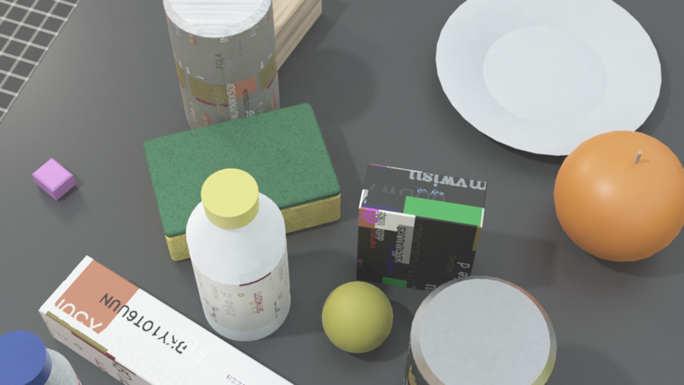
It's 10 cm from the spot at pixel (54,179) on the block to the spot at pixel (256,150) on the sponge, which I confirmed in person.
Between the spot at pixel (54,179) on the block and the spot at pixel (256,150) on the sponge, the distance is 10 cm.
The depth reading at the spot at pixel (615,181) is 46 cm.
